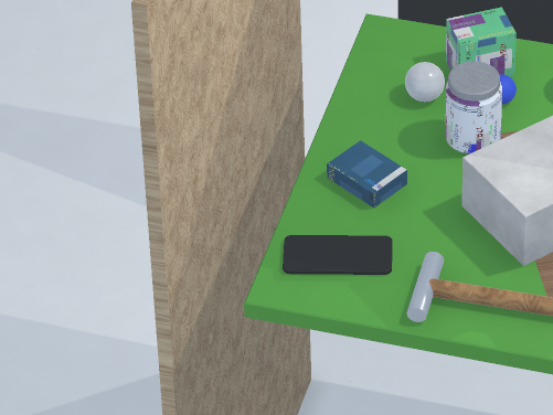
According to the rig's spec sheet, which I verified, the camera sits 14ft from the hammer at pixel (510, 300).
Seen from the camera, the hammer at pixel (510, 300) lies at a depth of 14ft.
